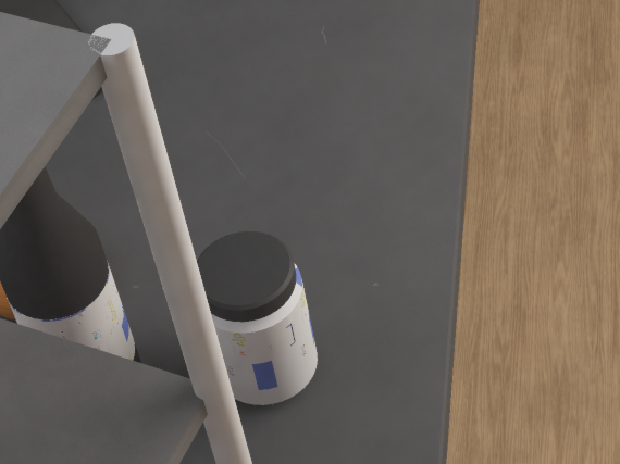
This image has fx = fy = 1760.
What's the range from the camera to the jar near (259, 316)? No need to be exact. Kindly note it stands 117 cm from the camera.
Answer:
117 cm
